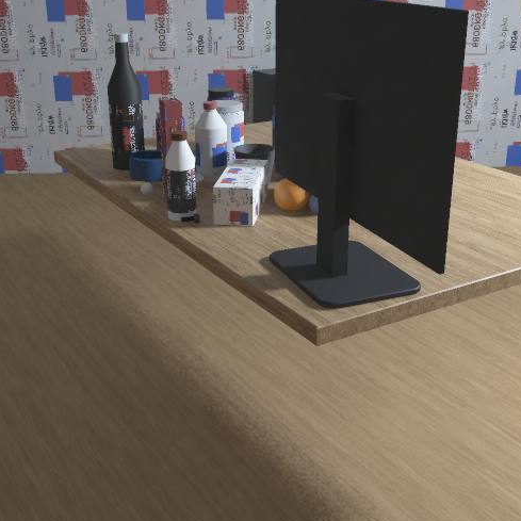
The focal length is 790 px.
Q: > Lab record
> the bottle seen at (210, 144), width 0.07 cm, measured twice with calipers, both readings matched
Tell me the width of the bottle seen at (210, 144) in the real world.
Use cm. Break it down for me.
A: 0.07 cm can't be right, so I'll go by the picture.
Distance ≈ 168.5 cm
Opposite edges: (195, 141), (226, 141)
Size in pixels = 226 - 195 = 31 px
Physical size = distance * size in pixels / focal length = 168.5 * 31 / 790 = 6.6 cm
